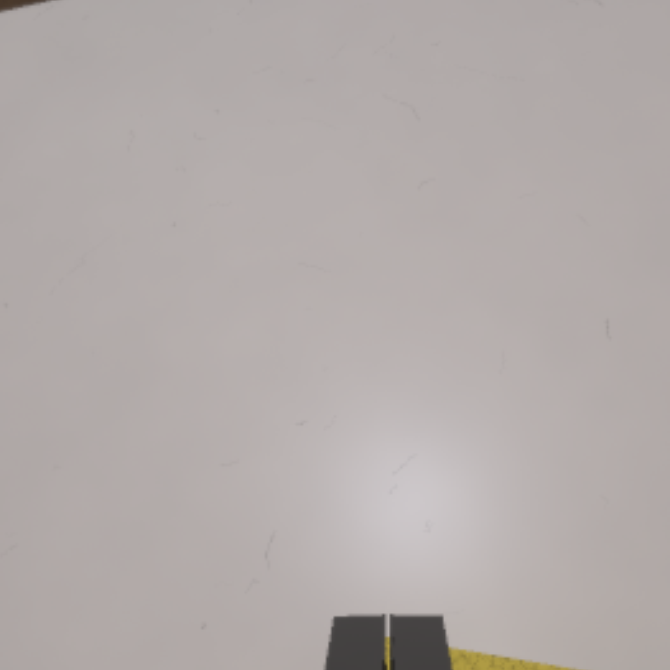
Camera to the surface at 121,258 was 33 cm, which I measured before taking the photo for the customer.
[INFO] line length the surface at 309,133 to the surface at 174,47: 12 cm
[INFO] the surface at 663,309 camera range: 26 cm
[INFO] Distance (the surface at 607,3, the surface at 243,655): 36 cm
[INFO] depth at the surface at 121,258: 33 cm
